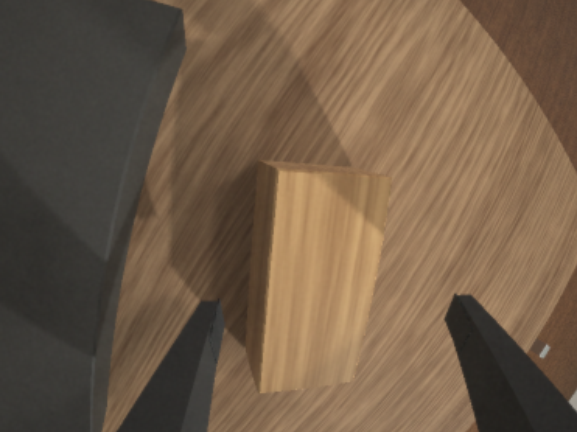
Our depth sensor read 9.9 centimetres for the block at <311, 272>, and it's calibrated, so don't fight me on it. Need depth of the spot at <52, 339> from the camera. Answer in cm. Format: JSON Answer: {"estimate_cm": 7}
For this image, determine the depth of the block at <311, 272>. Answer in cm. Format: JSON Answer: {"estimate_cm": 9.9}
